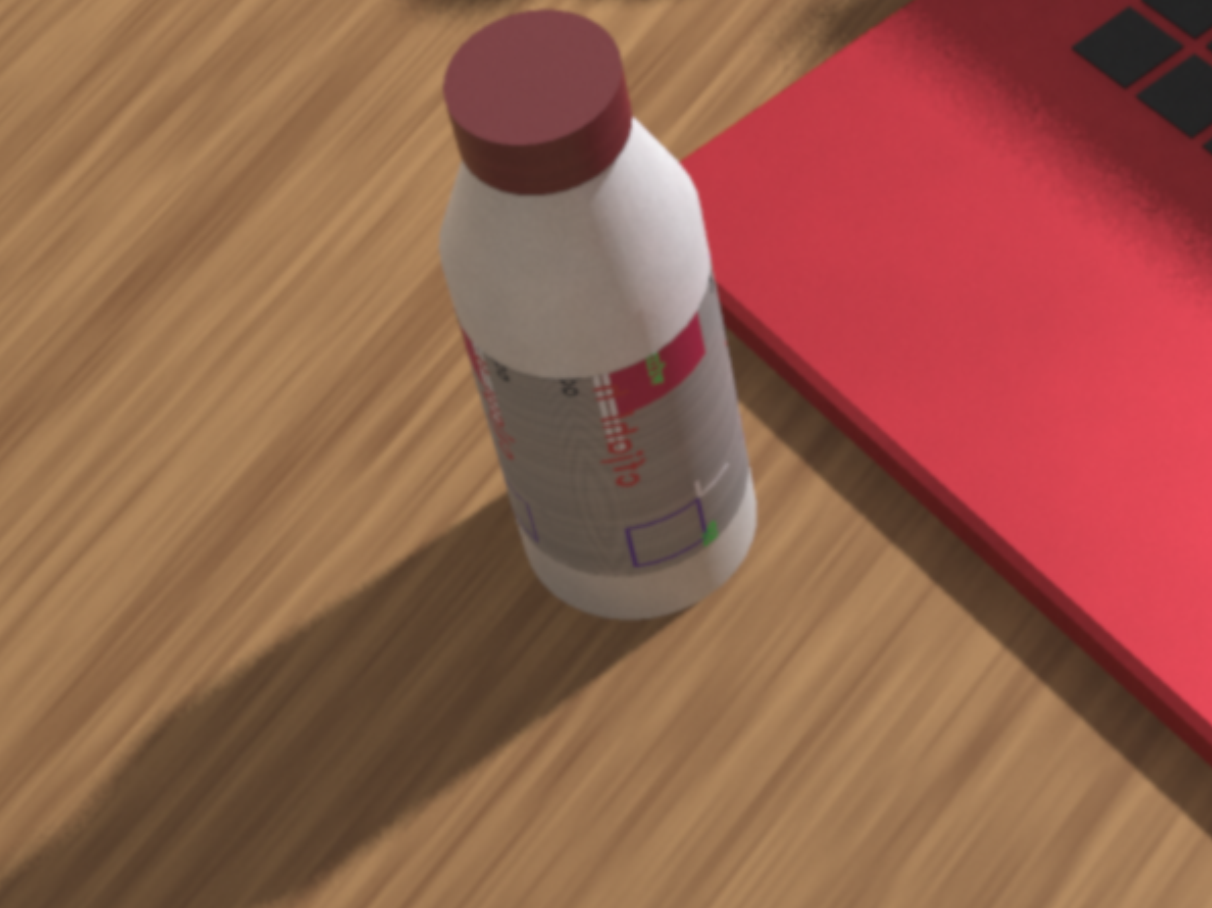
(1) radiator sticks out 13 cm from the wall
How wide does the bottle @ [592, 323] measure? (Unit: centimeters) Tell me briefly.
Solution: The bottle @ [592, 323]: about 4.5 centimetres.
